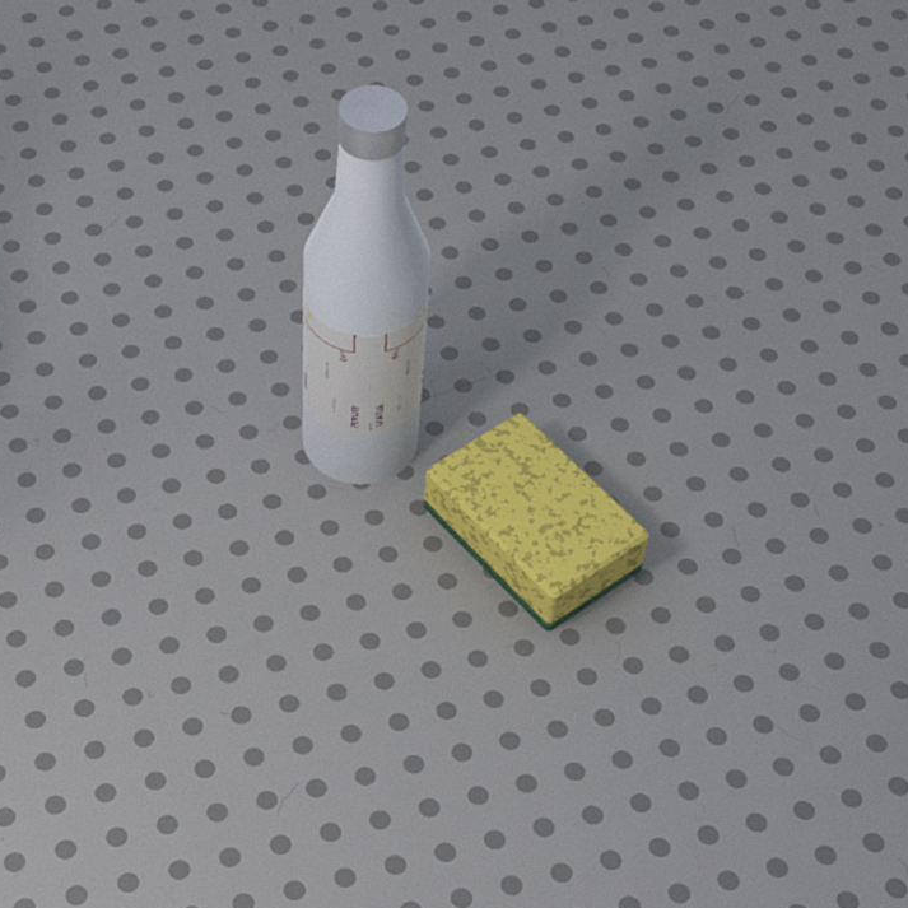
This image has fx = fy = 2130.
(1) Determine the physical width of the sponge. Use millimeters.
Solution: Something like 69 millimetres.
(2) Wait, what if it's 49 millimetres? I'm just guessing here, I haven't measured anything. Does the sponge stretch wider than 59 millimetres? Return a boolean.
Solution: True
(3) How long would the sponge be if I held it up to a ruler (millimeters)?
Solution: 102 millimetres or so.
